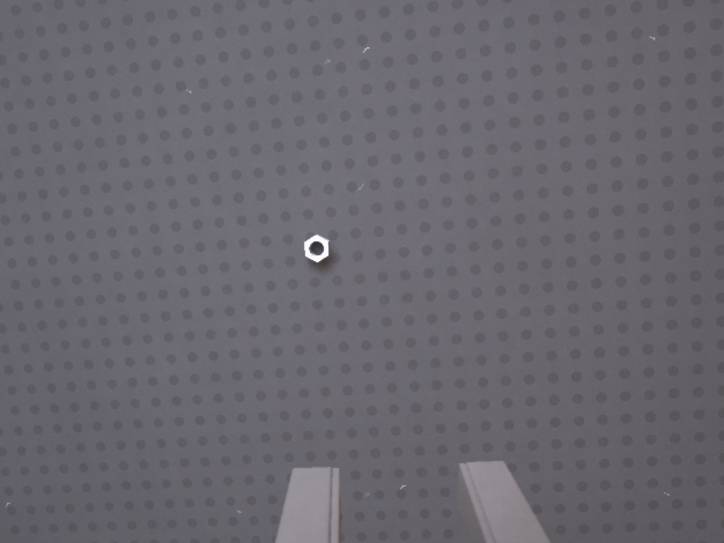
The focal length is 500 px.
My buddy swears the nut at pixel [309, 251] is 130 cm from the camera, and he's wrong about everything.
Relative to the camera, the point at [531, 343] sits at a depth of 27.5 cm.
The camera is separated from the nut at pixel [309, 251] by 27.2 cm.
